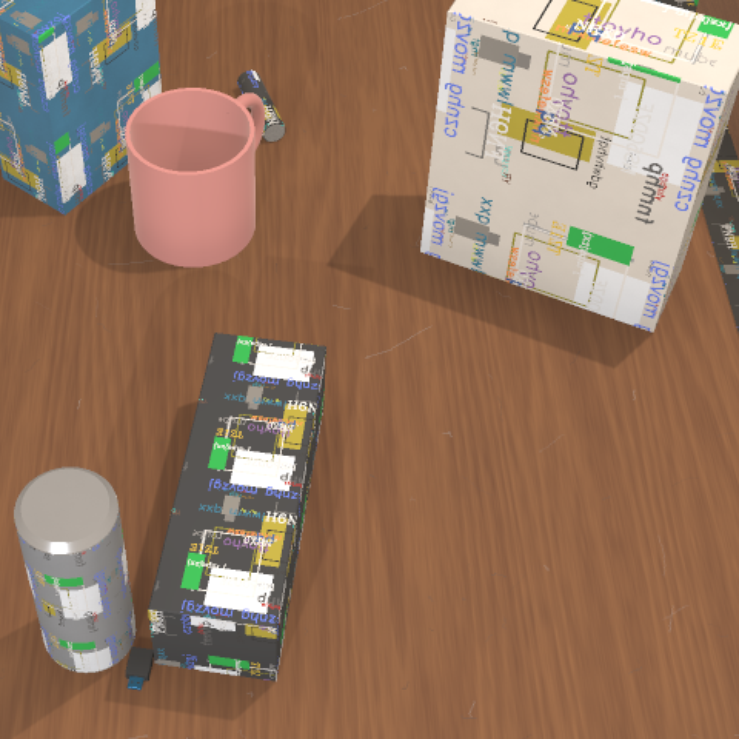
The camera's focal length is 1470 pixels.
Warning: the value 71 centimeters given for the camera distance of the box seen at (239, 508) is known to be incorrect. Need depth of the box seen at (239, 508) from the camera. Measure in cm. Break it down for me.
Actual span ~ 20.5 cm
Edges: (207, 670), (265, 340)
Span in the image = sqrt((265 - 207)**2 + (670 - 340)**2) = 335 px
Depth = focal length * actual span / span in the image = 1470 * 20.5 / 335 = 90.0 cm
